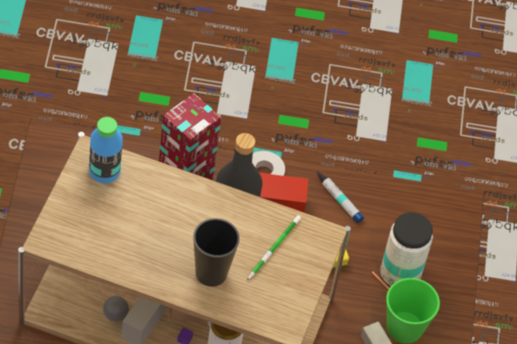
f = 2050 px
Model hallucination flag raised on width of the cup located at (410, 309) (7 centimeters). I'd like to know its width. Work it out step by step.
Depth ≈ 341.9 cm
Edges: (386, 310), (437, 310)
Apparent size = 437 - 386 = 51 px
Real size = depth · apparent size / focal length = 341.9 · 51 / 2050 = 8.5 cm
